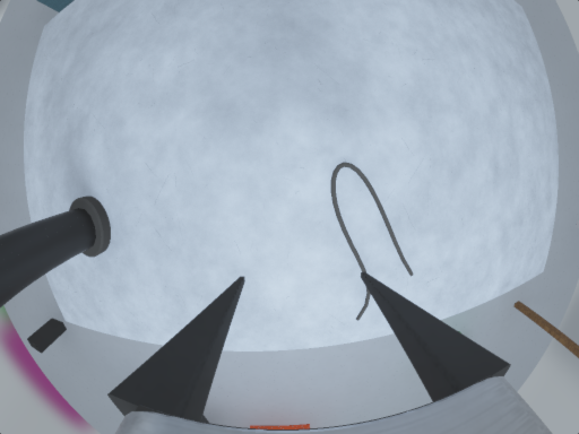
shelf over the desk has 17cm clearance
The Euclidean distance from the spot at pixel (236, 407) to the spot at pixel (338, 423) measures 88.6cm.
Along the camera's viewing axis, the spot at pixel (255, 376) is 112.2cm out.
